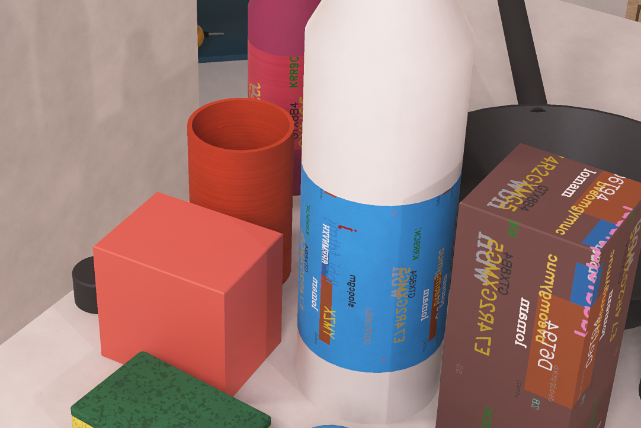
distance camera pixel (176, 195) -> ~163.6 centimetres
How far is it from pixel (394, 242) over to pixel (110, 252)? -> ~17.3 centimetres
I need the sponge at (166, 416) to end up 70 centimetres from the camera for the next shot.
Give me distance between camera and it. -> ~74.8 centimetres
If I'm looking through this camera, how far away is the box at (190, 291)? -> ~75.9 centimetres
